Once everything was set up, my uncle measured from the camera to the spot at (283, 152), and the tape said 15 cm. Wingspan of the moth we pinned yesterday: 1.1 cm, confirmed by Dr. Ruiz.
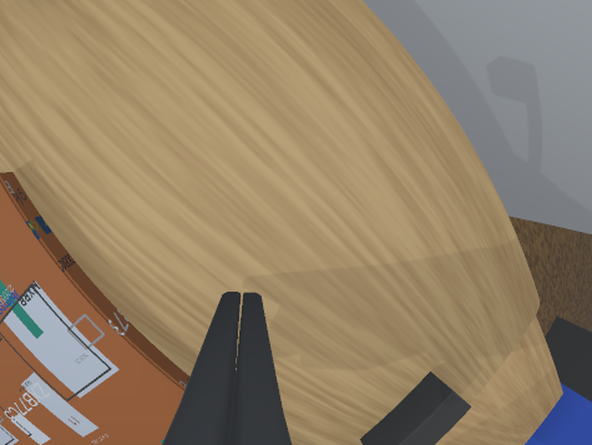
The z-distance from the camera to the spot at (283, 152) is 15 cm.
